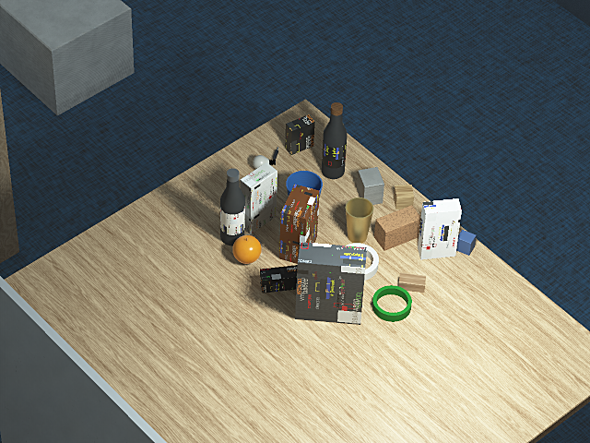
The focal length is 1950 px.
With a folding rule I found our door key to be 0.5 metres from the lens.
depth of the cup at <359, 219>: 4.7 metres
